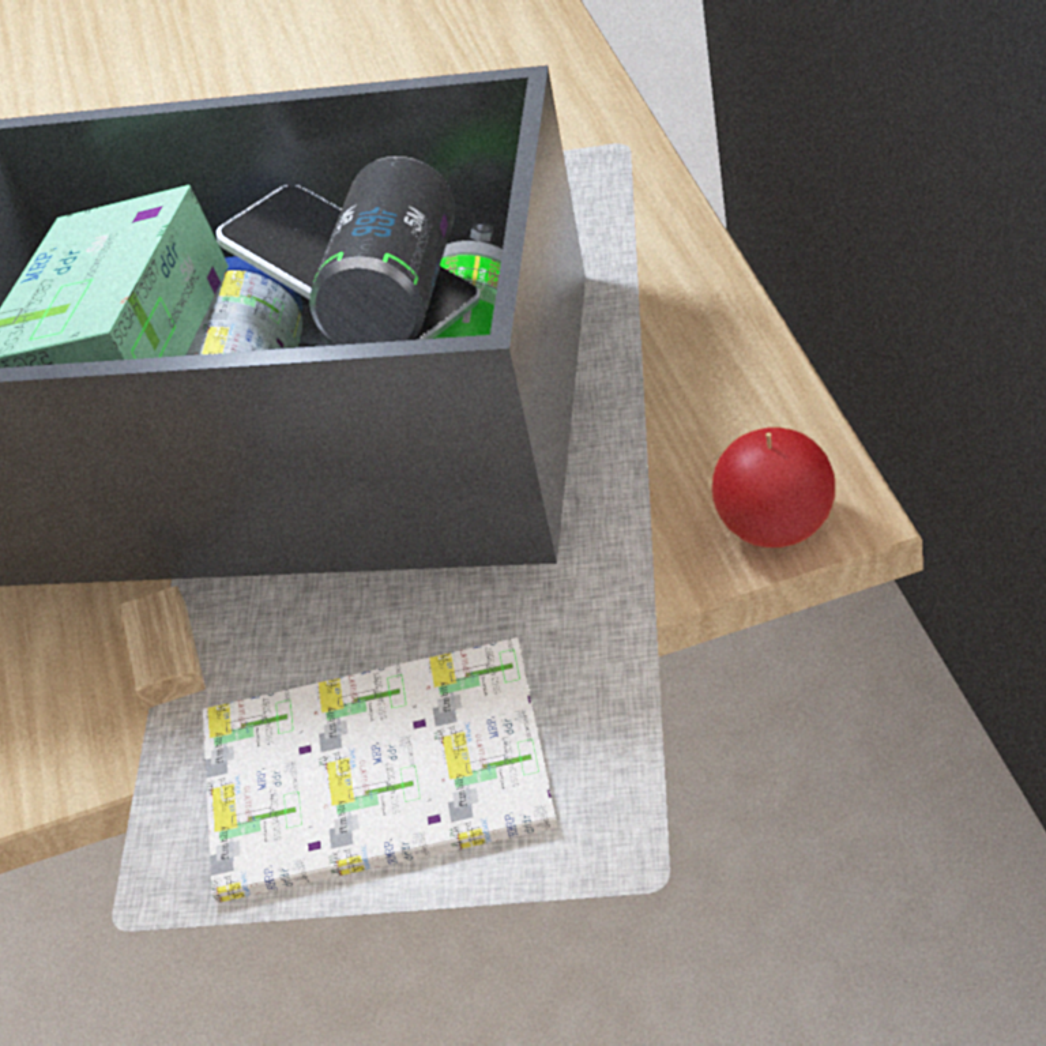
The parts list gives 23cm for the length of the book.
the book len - 23cm
